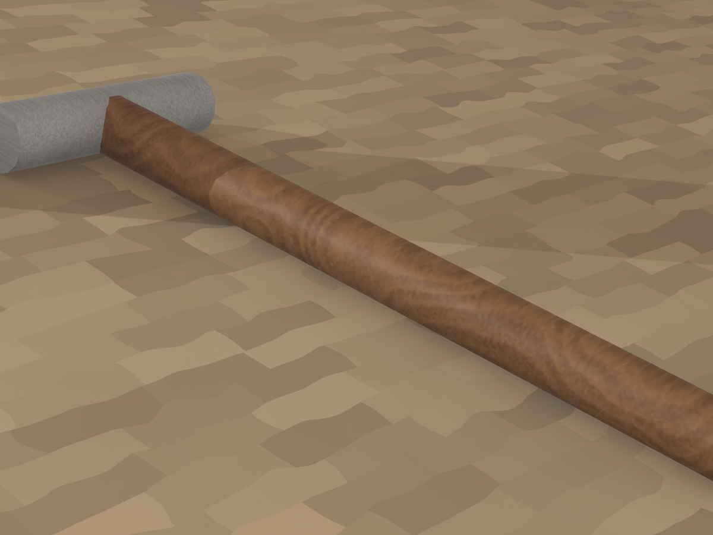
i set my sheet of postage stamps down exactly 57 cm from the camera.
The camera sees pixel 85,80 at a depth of 68.6 cm.
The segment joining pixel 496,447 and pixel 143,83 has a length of 24.4 cm.
